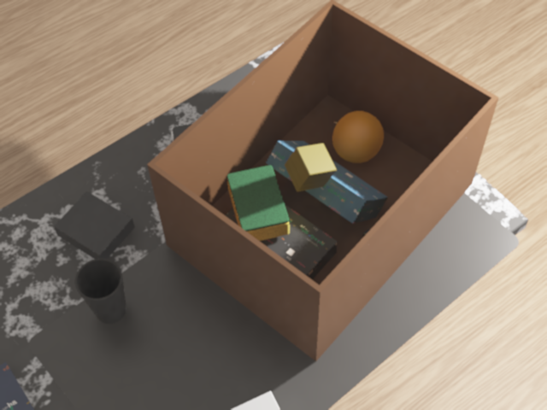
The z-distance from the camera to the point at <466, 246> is 1.4 m.
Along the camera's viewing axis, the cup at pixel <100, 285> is 1.3 m out.
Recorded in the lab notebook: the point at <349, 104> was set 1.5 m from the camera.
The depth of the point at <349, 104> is 1.5 m.
